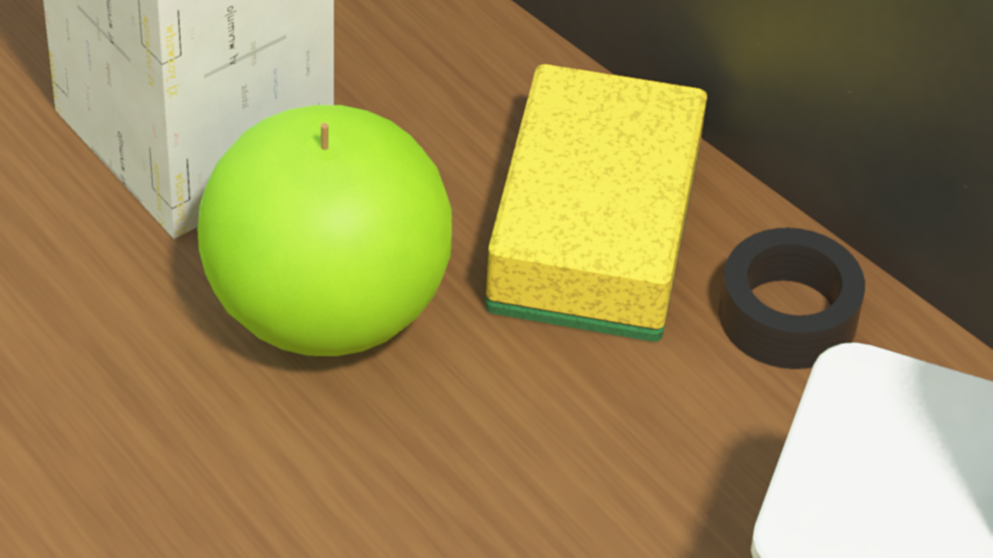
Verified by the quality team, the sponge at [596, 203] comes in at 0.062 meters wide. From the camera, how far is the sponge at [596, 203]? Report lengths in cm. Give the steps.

Actual span = 6.2 cm (given)
Opposite edges: (505, 183), (685, 219)
Apparent span = √((685 - 505)² + (219 - 183)²) = 184 px
Focal length ≈ 2670 px
Distance = focal length × actual span / apparent span = 2670 × 6.2 / 184 = 90.0 cm
